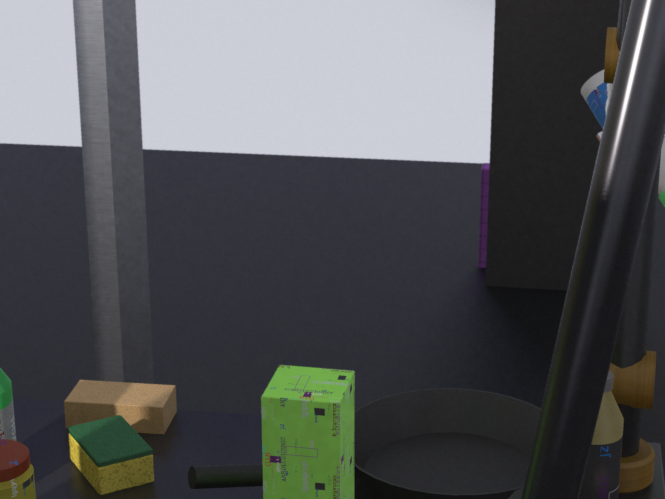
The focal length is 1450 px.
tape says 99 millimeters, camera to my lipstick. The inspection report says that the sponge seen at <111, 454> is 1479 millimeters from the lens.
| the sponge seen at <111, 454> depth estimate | 1479 millimeters. |
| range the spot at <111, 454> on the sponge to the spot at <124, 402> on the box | 133 millimeters. |
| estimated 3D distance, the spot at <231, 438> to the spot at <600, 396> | 562 millimeters. |
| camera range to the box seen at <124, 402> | 1606 millimeters. |
